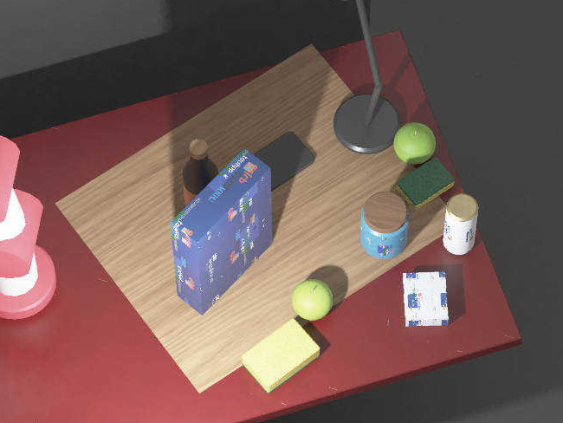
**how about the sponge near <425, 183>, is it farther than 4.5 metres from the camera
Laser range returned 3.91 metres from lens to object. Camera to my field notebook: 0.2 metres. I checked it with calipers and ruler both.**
no

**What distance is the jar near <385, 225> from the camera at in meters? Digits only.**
3.8

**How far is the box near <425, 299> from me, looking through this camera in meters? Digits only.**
3.83

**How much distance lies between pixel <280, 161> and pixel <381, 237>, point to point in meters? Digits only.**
0.22

